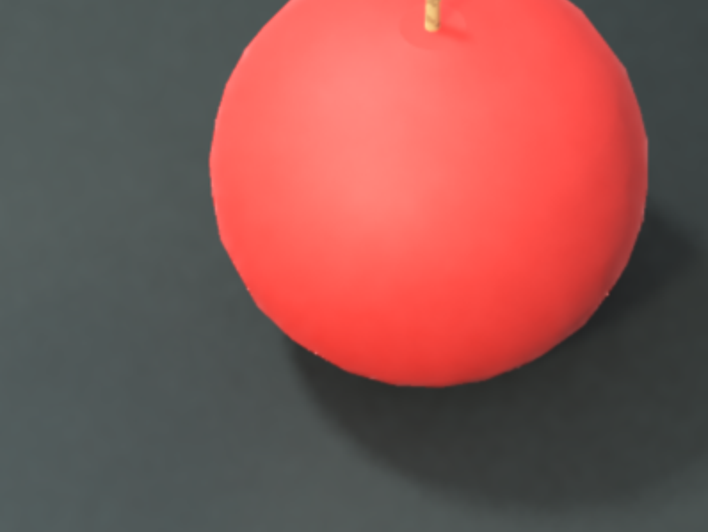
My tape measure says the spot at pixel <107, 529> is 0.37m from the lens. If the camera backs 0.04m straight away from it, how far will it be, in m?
Going by the figure you gave, it's 0.41m.
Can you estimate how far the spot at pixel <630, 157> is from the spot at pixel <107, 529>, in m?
I get 0.105m.
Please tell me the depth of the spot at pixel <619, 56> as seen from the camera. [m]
It's 0.438m away.
